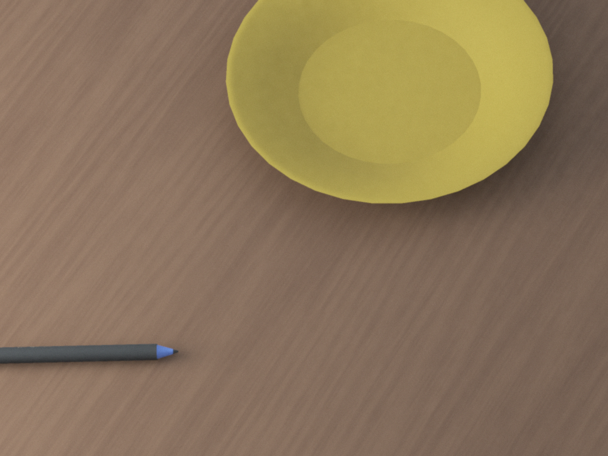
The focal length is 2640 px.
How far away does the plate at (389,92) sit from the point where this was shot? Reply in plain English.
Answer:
The depth of the plate at (389,92) is 1.39 m.
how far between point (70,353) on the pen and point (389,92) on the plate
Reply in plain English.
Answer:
In the real scene, point (70,353) on the pen and point (389,92) on the plate are separated by 0.23 m, point to point.
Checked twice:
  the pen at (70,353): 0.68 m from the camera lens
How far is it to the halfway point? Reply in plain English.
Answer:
Going by the figure you gave, it's 0.34 m.
